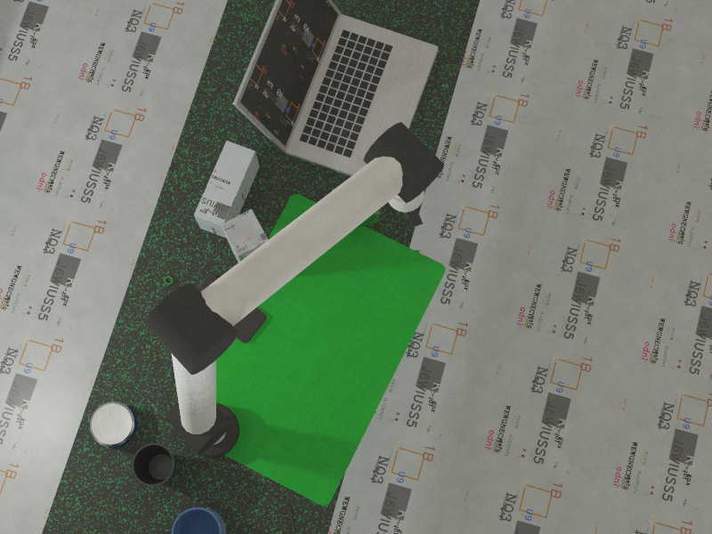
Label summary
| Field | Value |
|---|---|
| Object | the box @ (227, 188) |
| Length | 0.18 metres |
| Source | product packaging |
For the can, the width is 0.09 metres.
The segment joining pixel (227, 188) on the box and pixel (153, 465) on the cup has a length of 0.55 metres.
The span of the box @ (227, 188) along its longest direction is 0.18 metres.
